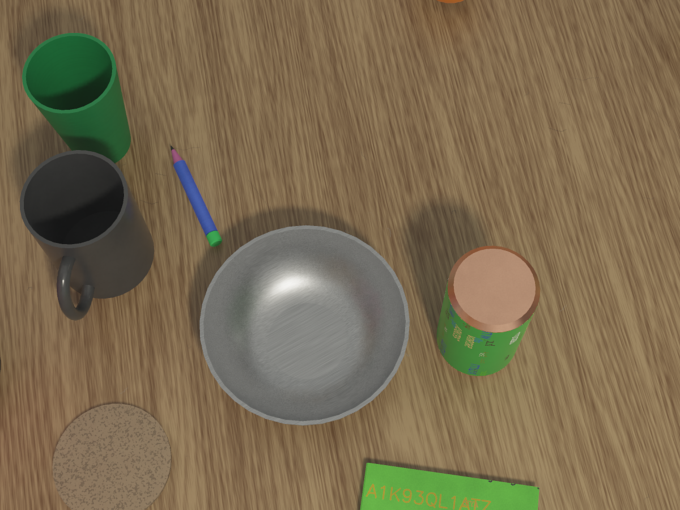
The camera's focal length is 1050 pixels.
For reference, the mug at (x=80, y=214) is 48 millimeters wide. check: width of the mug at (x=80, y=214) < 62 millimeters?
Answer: Yes
